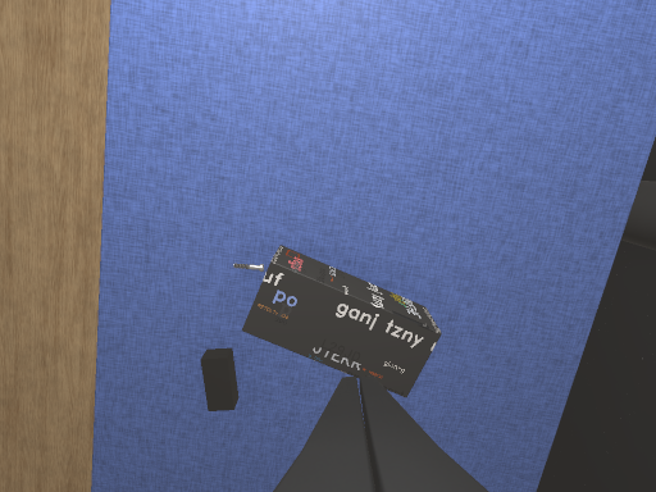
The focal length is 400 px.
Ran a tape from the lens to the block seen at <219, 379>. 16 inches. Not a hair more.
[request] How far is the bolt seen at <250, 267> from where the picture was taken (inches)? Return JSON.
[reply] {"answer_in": 15.6}
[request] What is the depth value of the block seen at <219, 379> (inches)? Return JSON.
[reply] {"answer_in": 16}
